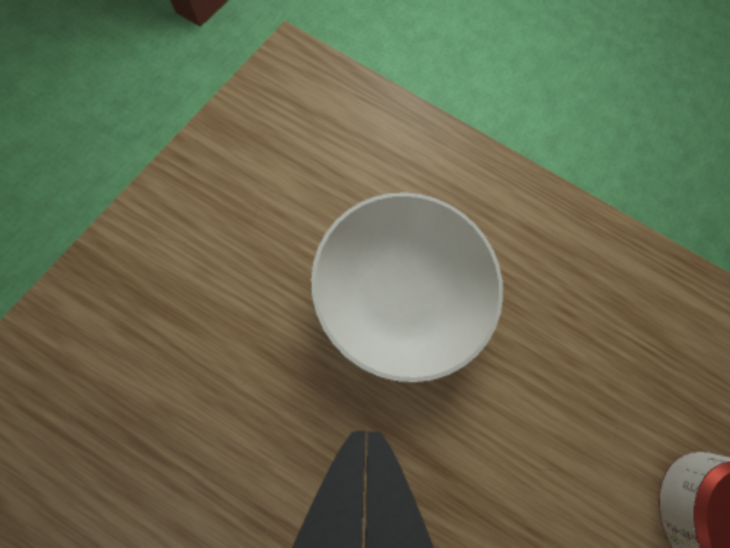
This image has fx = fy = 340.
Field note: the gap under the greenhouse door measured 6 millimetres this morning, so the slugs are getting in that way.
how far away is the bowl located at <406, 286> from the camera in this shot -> Its depth is about 276 millimetres.
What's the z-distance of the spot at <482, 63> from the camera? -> The camera is 1370 millimetres from the spot at <482, 63>.
